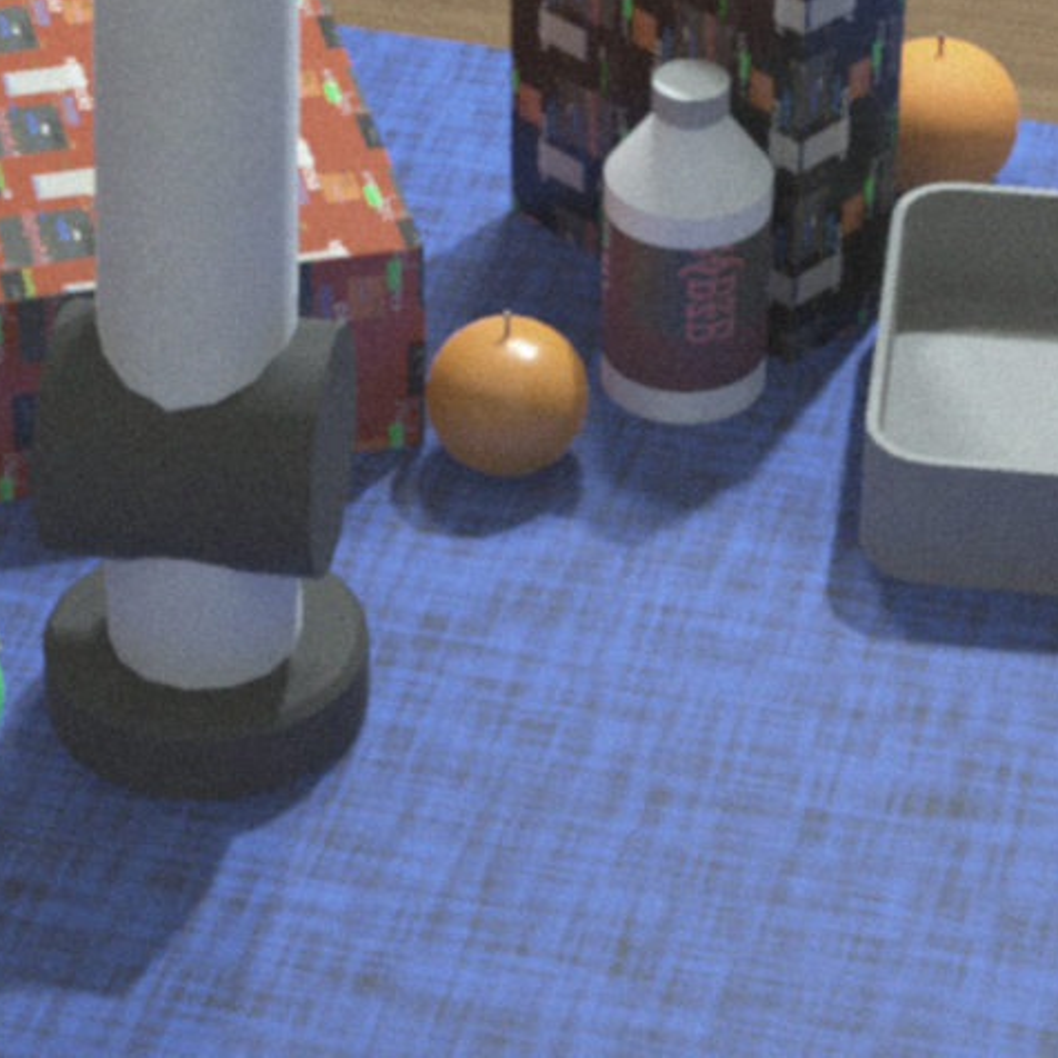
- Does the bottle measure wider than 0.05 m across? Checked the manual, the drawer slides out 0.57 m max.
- Yes
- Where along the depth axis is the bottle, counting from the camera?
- 1.87 m
